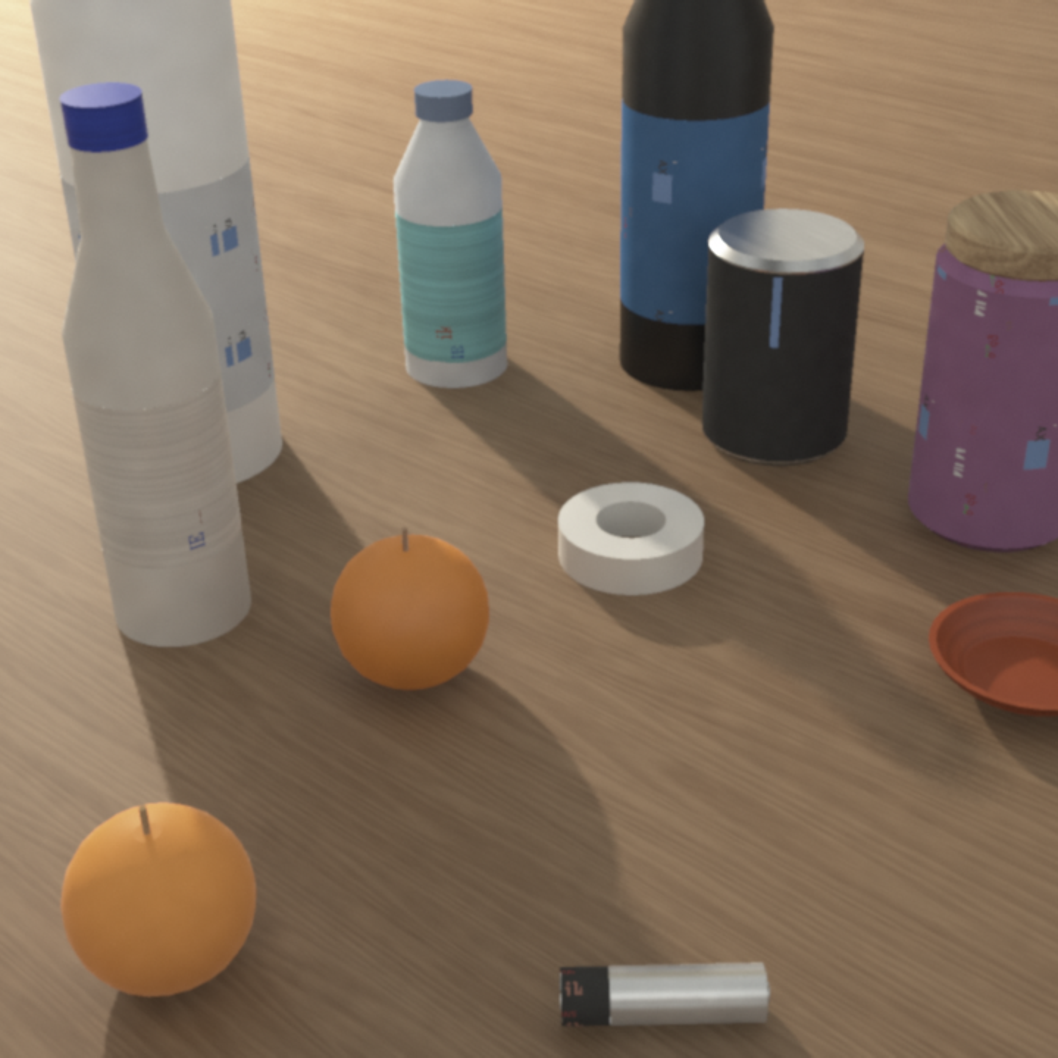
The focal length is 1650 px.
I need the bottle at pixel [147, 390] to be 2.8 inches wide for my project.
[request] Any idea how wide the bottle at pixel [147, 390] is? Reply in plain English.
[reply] roughly 2.3 inches
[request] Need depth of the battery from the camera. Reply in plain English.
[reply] It's 20.3 inches away.
